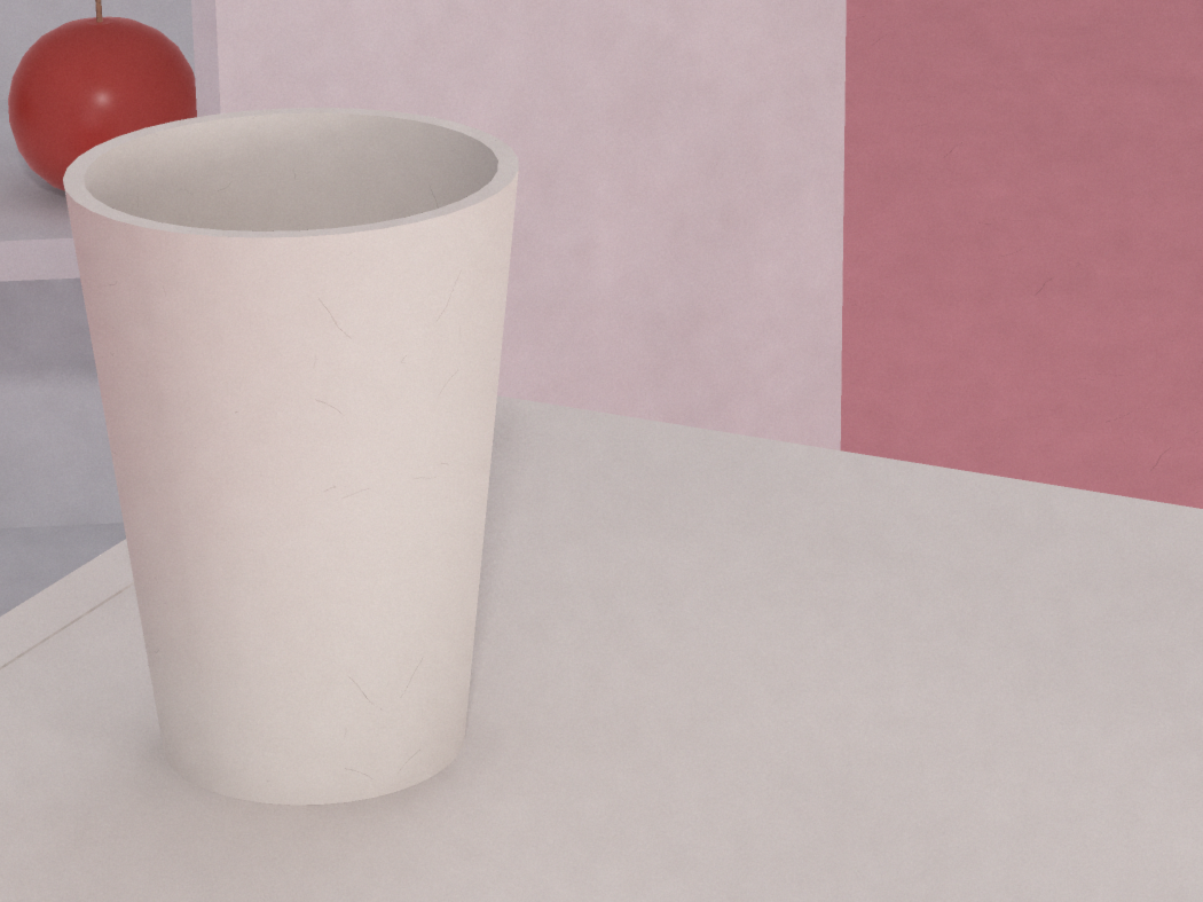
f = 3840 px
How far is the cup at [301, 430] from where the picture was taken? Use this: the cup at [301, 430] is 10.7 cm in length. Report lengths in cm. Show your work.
Actual size ≈ 10.7 cm (given)
Edges: (291, 108), (291, 804)
Size in pixels = 804 - 108 = 696 px
Depth = focal length · actual size / size in pixels = 3840 · 10.7 / 696 = 59.0 cm
